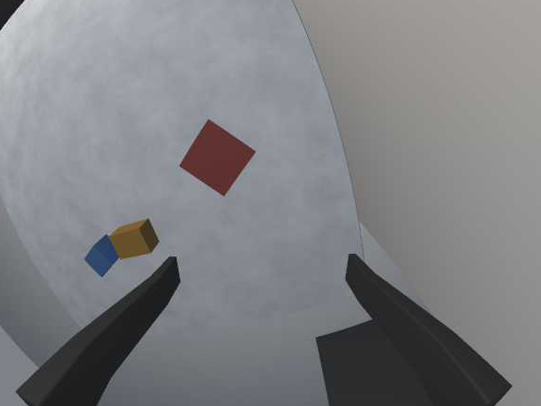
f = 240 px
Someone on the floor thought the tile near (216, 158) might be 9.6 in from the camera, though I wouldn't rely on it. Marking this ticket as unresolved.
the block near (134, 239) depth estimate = 12.2 in
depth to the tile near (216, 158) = 12.2 in
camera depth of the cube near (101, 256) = 12.2 in
